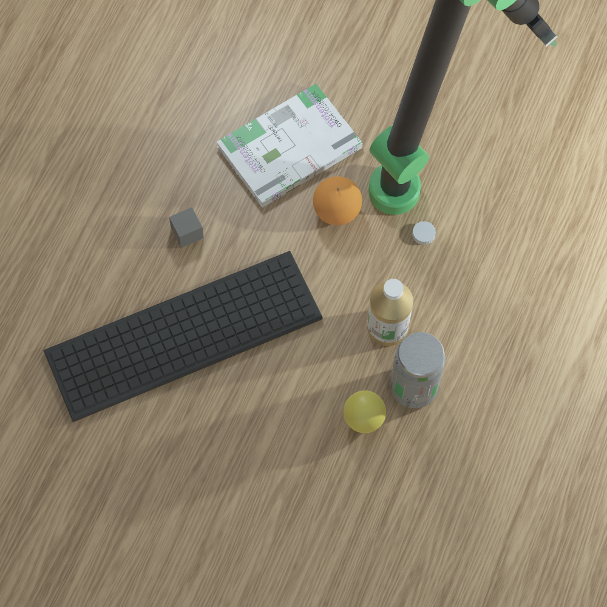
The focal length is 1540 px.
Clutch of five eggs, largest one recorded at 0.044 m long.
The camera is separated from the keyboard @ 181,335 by 2.5 m.
